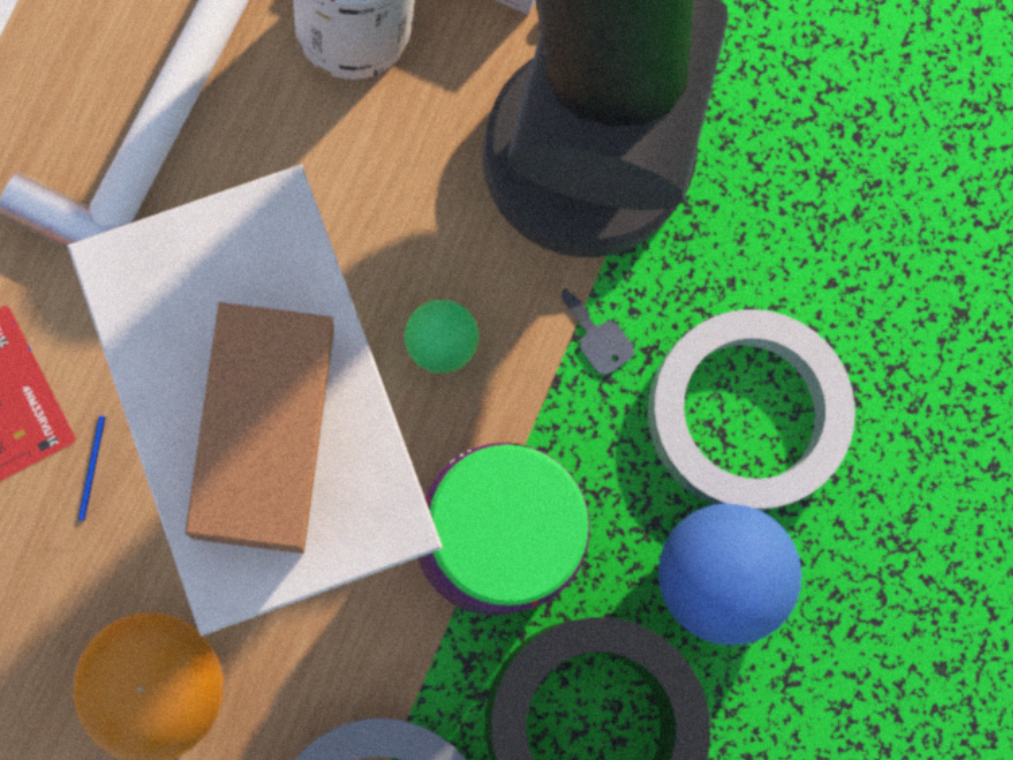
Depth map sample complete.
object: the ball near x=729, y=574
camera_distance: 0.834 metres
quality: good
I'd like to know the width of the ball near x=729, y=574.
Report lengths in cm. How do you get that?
Depth = 83.4 cm (given)
Edge pixels: (659, 574), (800, 574)
Apparent size = 800 - 659 = 141 px
Focal length ≈ 1870 px
Physical size = depth × apparent size / focal length = 83.4 × 141 / 1870 = 6.3 cm
